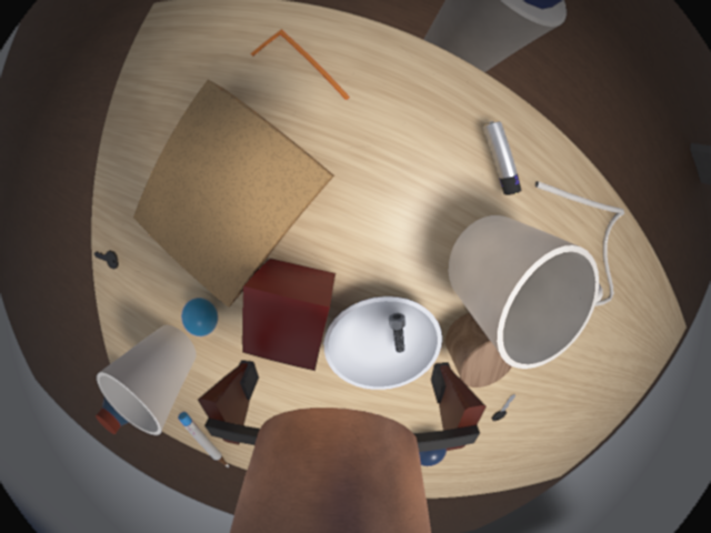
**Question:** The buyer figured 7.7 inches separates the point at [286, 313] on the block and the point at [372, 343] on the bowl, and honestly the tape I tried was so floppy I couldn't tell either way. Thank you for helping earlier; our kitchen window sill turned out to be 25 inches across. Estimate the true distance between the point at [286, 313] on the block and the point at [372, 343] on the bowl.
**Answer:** 3.4 inches

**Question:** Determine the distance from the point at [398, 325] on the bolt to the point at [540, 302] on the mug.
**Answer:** 4.2 inches

